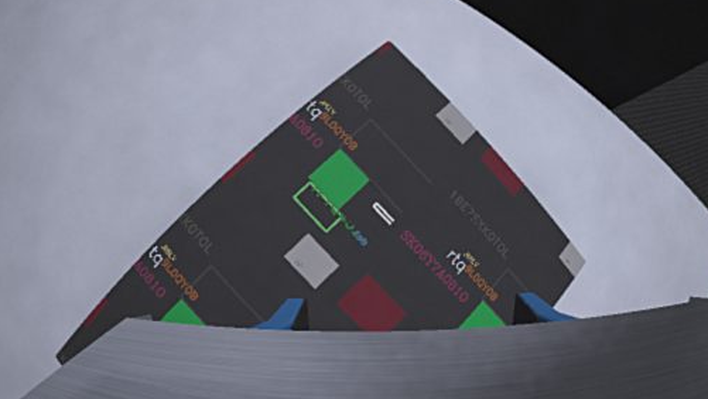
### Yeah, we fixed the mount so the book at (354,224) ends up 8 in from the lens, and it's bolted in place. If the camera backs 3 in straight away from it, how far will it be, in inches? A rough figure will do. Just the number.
11

